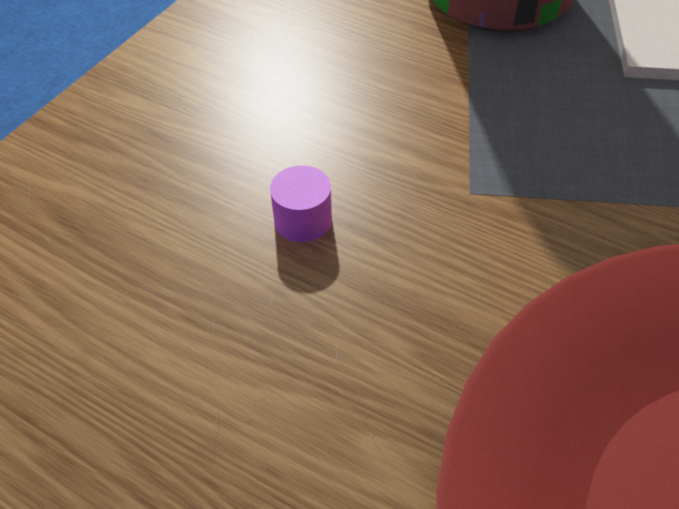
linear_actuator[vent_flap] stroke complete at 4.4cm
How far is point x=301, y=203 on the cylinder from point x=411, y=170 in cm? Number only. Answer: 6.4
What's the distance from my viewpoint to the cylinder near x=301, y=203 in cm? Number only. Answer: 29.4
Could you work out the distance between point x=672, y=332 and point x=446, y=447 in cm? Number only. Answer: 10
